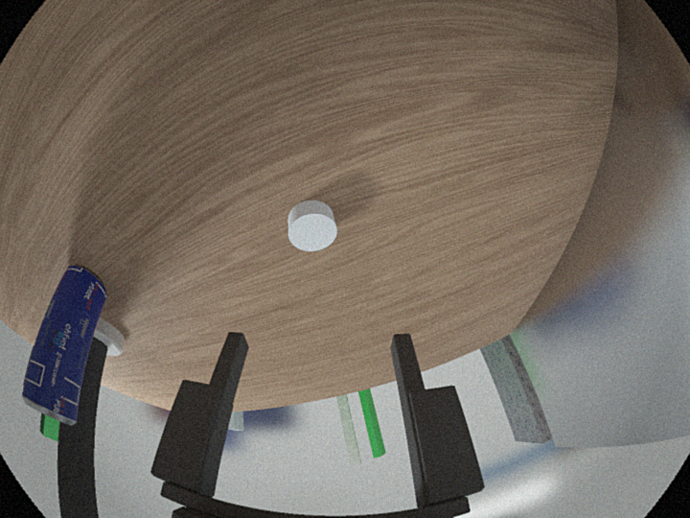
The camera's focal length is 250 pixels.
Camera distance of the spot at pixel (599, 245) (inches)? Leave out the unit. 7.5
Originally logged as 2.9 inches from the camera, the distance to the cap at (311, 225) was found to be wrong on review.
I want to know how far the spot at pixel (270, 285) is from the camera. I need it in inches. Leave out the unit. 7.7
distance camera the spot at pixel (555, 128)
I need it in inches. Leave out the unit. 4.9
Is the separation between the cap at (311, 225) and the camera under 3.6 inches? no
